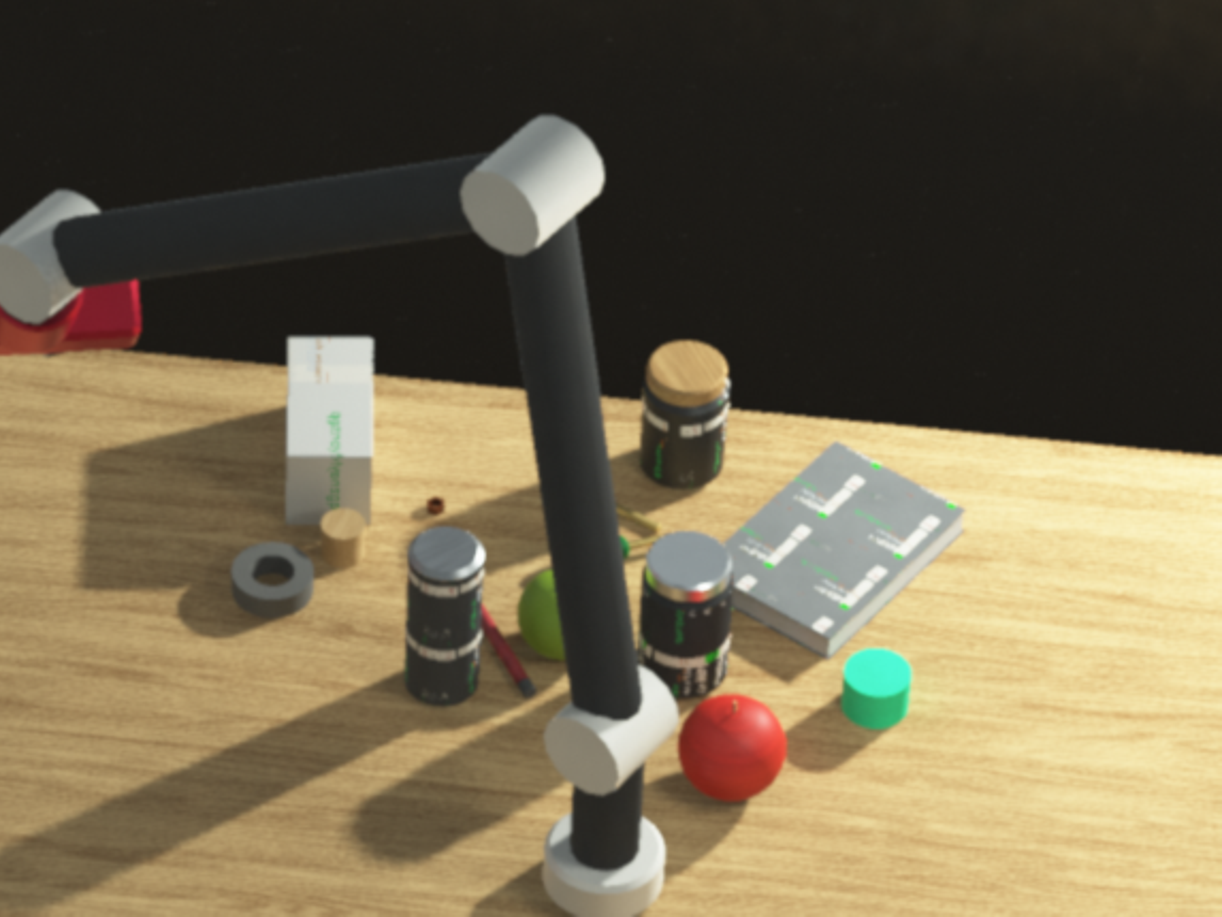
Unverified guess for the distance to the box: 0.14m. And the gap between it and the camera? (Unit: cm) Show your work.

Actual size ≈ 6.0 cm
Edge pixels: (288, 430), (372, 430)
Size in the image = 372 - 288 = 84 px
Focal length ≈ 6940 px
Distance = focal length × actual size / size in the image = 6940 × 6.0 / 84 = 495.7 cm
